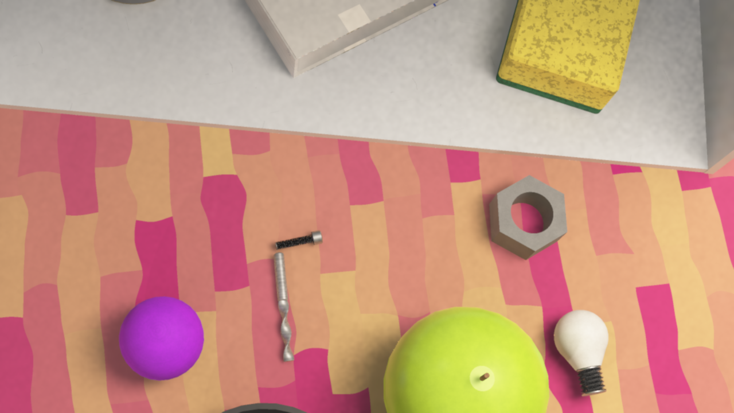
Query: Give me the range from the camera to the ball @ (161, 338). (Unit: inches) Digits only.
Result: 19.7
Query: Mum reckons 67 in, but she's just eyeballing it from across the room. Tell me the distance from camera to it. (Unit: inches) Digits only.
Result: 19.7
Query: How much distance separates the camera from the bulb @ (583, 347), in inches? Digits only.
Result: 21.3
